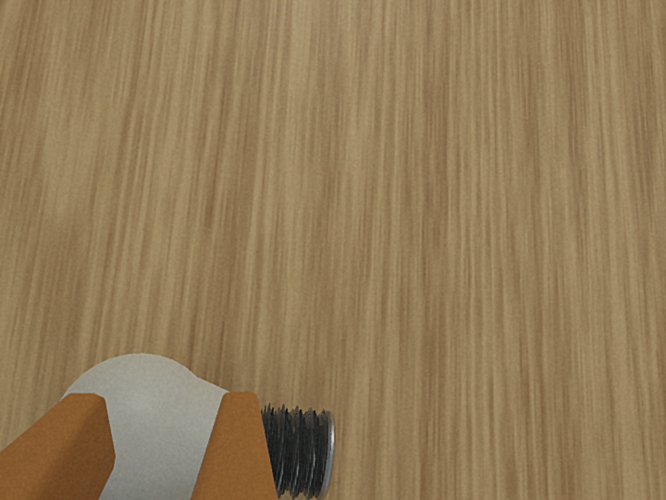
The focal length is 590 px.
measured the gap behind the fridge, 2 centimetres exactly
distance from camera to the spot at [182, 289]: 19.7 centimetres
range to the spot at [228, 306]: 19.9 centimetres
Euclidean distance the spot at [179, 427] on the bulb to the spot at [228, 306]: 5.5 centimetres
